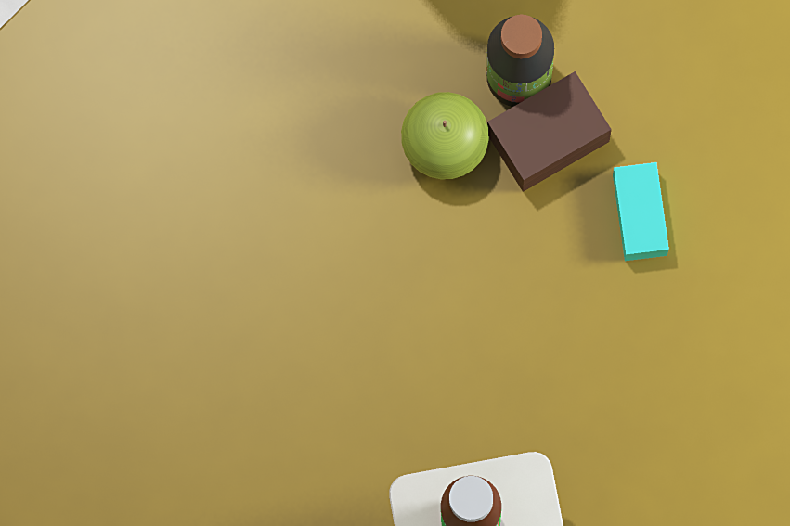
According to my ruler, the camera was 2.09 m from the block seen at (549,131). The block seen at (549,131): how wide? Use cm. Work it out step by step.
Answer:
Depth = 209.0 cm (given)
Edge pixels: (502, 158), (595, 104)
Size in pixels = sqrt((595 - 502)**2 + (158 - 104)**2) = 108 px
Focal length ~ 3360 px
Physical size = depth * size in pixels / focal length = 209.0 * 108 / 3360 = 6.7 cm
